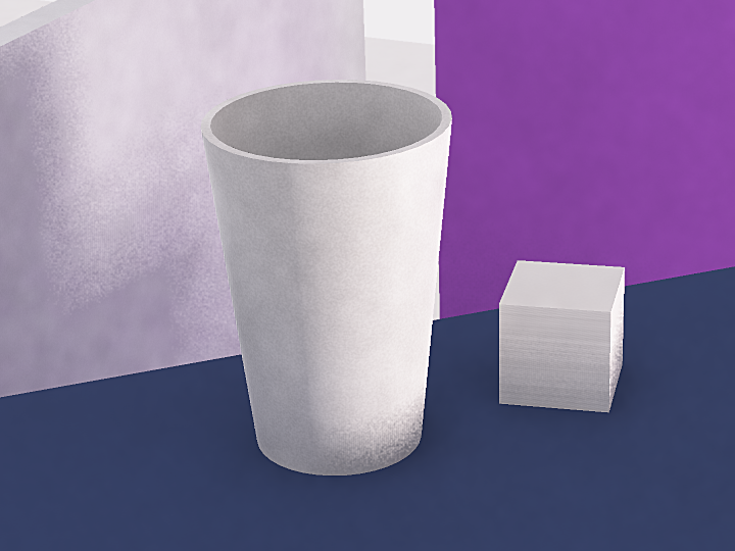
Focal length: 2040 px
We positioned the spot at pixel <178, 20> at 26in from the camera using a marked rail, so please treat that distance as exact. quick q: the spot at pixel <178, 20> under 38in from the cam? Yes.
